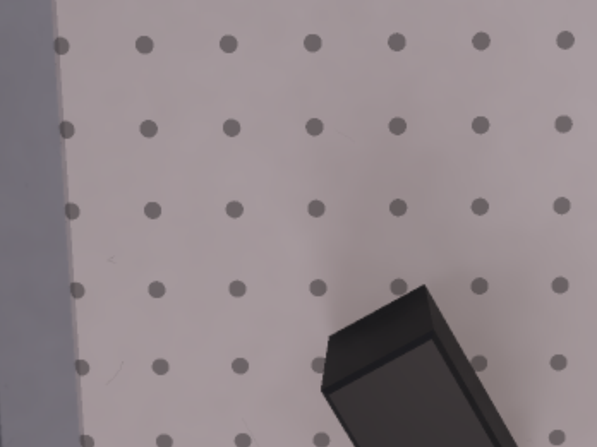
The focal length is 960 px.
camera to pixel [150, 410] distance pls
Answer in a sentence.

Pixel [150, 410] sits about 28.4 cm away.

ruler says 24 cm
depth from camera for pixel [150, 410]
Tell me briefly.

Depth: 24 cm.

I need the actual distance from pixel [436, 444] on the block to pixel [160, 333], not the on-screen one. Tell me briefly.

Straight line: 7.6 cm.

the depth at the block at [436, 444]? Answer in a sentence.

That's 19.5 cm.

